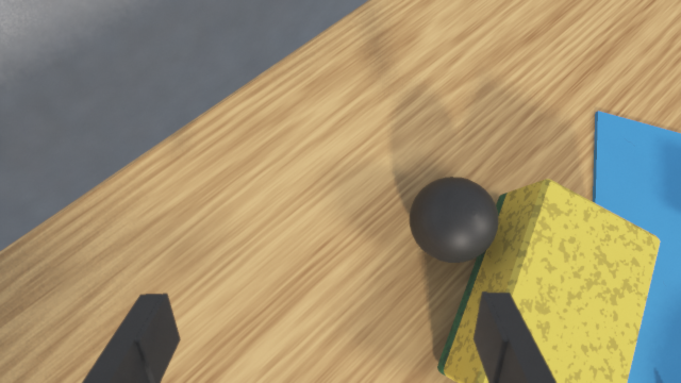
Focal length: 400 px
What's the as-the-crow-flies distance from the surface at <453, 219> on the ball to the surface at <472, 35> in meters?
0.126 meters.
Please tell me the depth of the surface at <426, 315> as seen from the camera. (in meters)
0.196 meters.
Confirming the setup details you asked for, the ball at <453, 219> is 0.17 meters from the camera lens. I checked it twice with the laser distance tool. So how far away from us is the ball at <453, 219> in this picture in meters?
0.17 meters.
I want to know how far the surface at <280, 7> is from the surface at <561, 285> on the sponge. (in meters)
0.548 meters.
